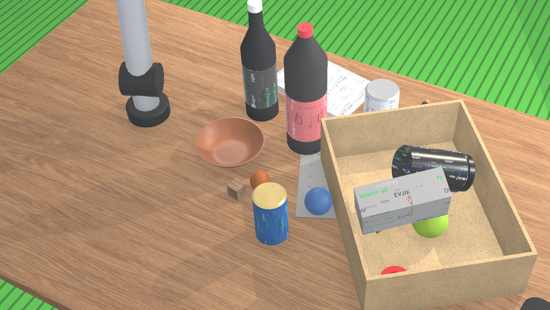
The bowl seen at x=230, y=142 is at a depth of 1.65 m.
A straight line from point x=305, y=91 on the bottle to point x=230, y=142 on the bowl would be 0.25 m long.
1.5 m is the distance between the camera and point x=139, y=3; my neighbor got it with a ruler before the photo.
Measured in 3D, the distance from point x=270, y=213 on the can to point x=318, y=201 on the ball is 0.12 m.
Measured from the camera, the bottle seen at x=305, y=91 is 1.46 m away.
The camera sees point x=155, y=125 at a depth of 1.67 m.
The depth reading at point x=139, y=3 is 1.5 m.
